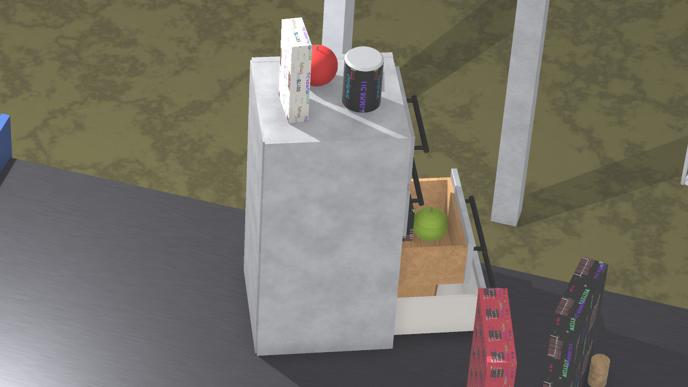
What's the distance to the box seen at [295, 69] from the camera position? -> 4.44 m
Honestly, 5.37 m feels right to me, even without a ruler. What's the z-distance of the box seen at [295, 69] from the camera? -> 4.44 m
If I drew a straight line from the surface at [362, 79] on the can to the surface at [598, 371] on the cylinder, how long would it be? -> 0.79 m
